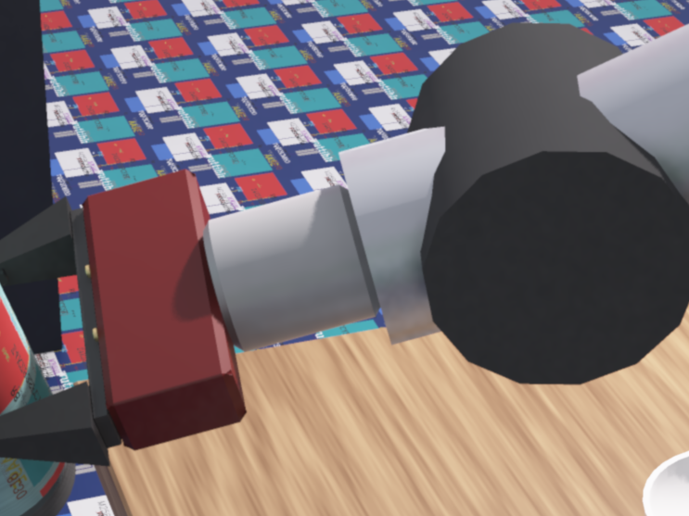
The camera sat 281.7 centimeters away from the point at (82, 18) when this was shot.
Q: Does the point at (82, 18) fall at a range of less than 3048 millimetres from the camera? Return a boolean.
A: true
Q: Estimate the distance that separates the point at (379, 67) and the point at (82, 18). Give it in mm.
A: 451 millimetres
